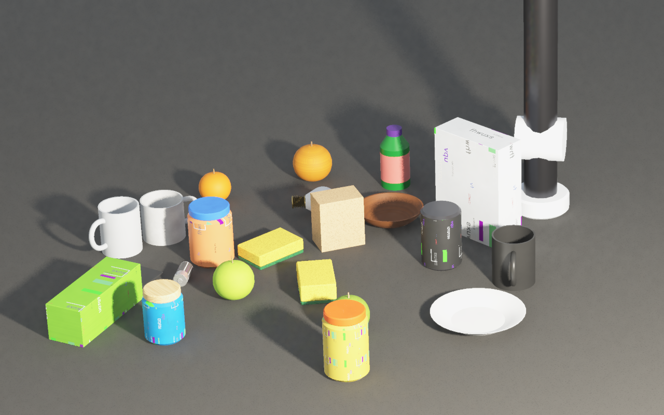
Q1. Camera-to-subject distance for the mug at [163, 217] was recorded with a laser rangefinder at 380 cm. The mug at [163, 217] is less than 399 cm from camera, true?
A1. Yep.

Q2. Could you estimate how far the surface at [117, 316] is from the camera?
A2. 360 cm.

